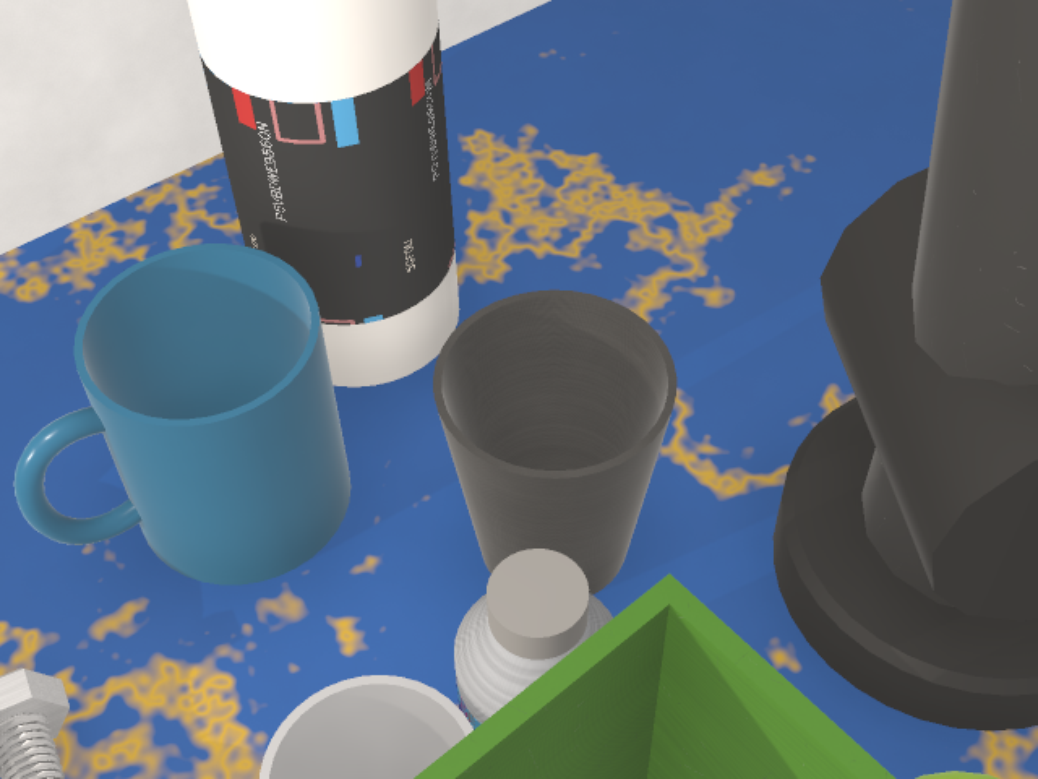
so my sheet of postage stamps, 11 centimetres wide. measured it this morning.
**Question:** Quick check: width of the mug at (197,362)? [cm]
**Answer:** approx. 10.5 centimetres

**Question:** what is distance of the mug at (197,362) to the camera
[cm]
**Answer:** approx. 56.2 centimetres

